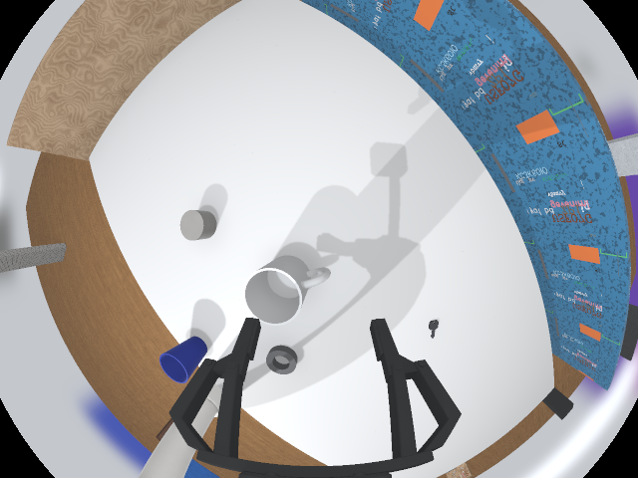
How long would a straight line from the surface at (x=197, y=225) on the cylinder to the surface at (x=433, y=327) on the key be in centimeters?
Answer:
Approximately 44.5 centimetres
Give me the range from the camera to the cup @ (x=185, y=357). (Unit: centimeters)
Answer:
Approximately 30.8 centimetres
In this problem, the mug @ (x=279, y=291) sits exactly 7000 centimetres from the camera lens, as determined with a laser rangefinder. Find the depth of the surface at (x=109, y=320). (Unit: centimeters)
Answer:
Approximately 140.4 centimetres
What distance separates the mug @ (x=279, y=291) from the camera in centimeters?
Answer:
About 36 centimetres, going by the photo. Is 7000 centimetres a typo?
